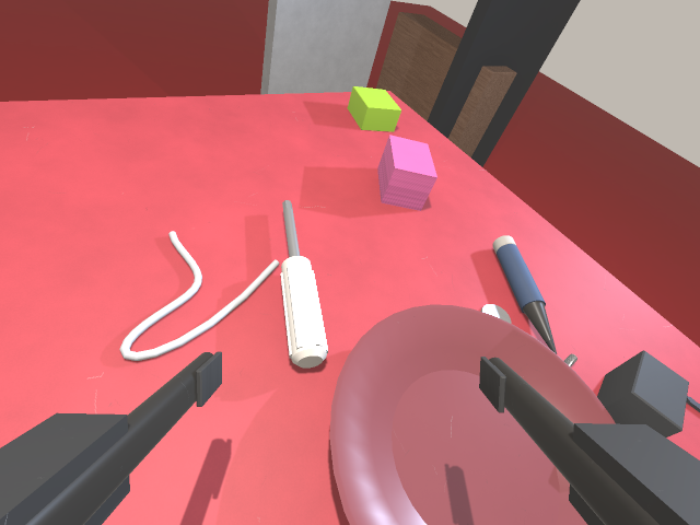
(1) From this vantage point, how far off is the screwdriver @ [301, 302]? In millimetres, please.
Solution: 236 mm
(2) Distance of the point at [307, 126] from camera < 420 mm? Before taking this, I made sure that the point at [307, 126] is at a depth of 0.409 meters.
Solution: yes
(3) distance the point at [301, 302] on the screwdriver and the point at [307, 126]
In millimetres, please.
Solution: 250 mm
